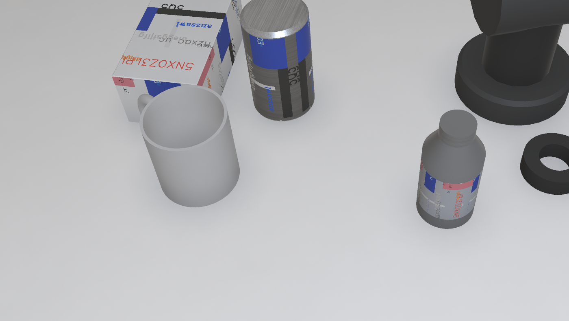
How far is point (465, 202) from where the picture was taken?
61.4 cm
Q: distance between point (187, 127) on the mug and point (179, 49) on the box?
8.3 cm
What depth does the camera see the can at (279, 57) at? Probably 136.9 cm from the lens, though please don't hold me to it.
66.5 cm
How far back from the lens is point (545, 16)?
61.6 cm
